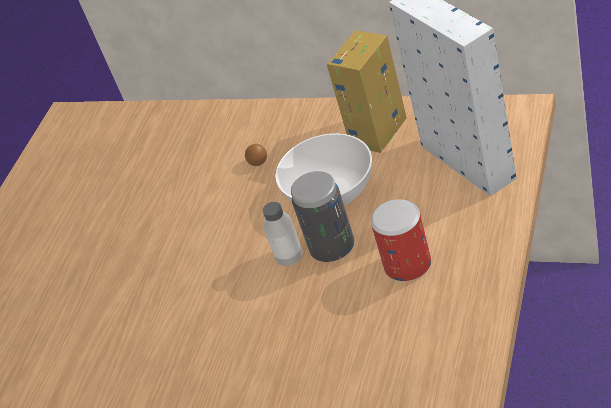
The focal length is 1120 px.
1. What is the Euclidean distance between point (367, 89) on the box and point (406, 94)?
Approx. 50 cm.
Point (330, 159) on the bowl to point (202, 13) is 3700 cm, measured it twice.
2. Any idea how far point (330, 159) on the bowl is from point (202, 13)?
I think there's been a mix-up: it looks like 58 cm, not 3700 cm.
